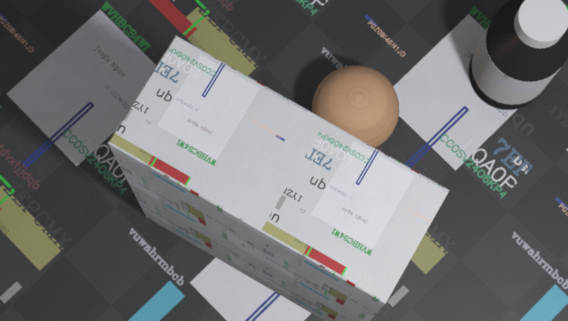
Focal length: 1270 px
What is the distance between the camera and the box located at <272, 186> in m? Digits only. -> 0.622
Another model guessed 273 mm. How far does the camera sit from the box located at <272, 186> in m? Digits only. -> 0.622
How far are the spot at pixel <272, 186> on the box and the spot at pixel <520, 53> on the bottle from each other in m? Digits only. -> 0.221
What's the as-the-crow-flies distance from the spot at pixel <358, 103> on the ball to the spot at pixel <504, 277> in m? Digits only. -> 0.153
